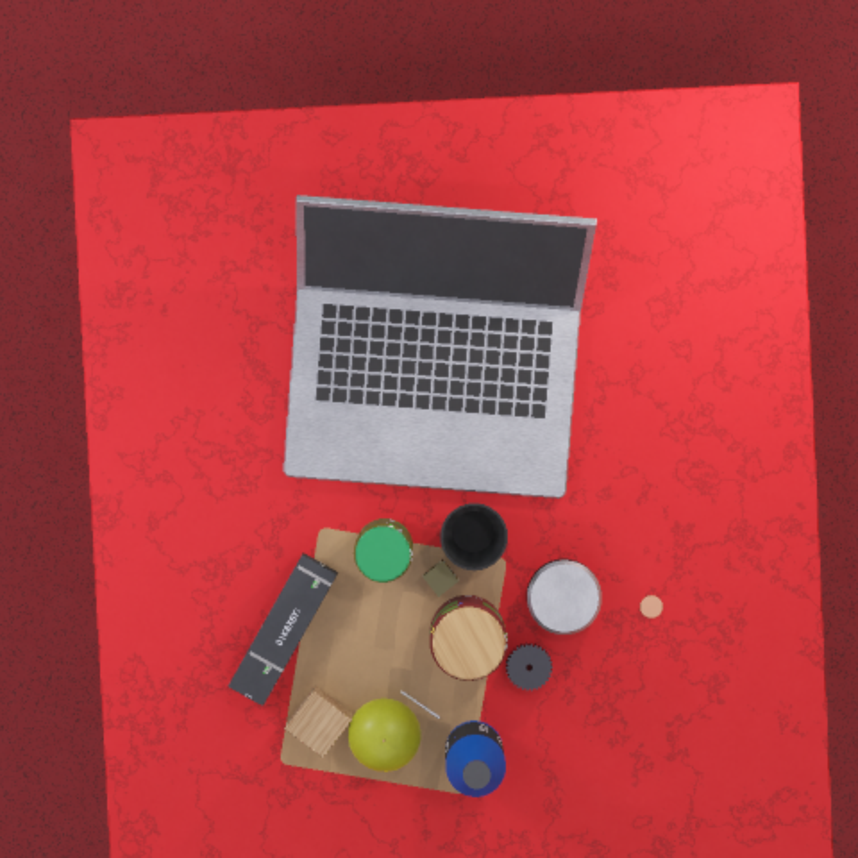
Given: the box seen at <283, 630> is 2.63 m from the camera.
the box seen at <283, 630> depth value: 2.63 m
